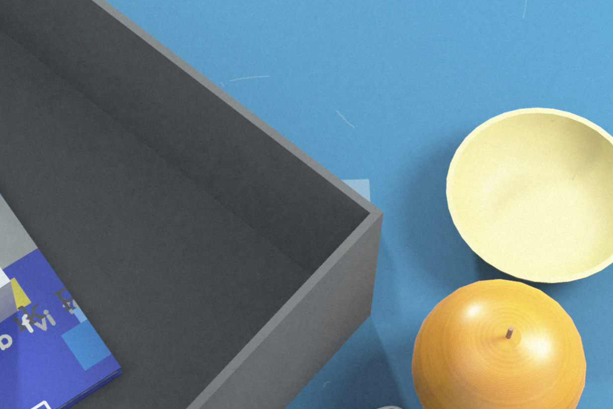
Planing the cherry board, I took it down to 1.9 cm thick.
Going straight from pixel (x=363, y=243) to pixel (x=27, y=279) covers 19.6 cm.
